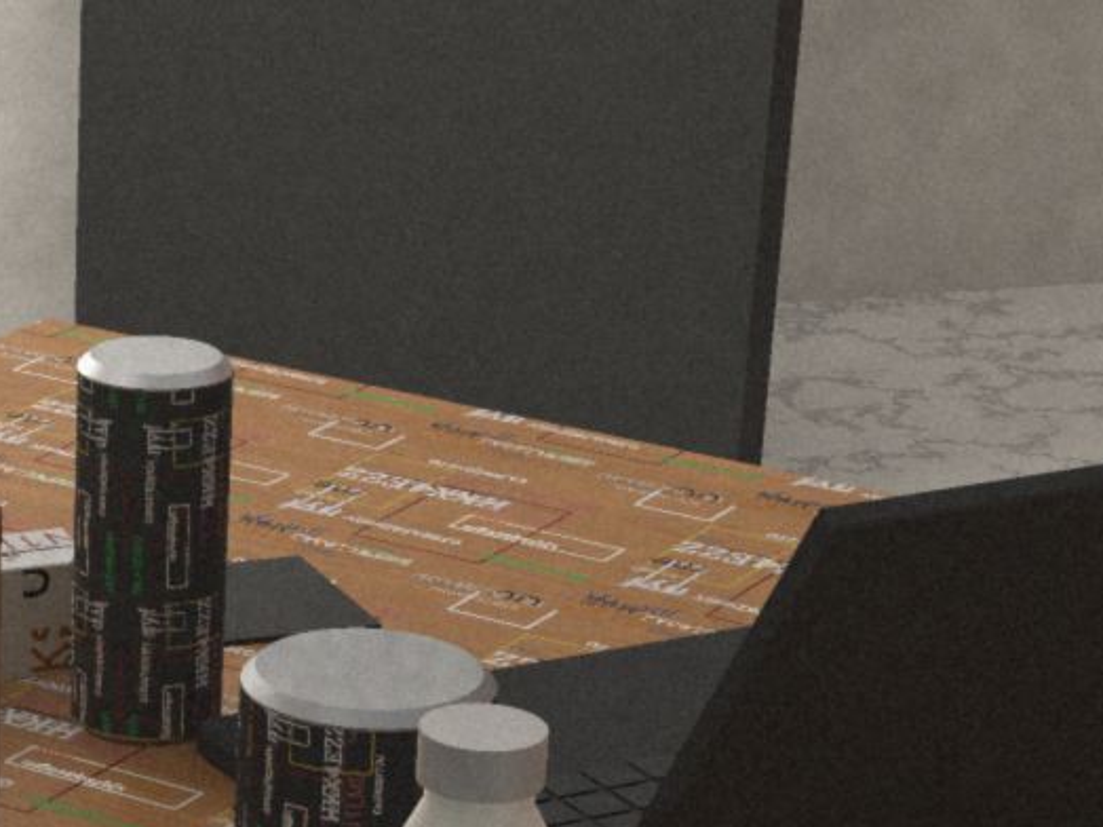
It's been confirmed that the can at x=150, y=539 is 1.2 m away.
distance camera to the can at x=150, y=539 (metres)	1.2
